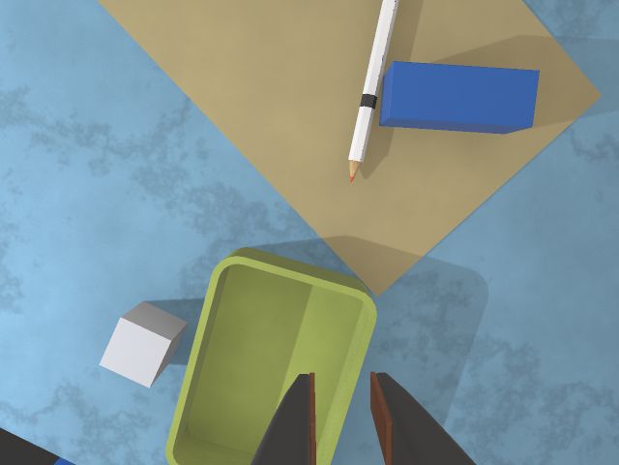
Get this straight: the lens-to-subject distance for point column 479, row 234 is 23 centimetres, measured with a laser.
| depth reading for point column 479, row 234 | 23 centimetres |
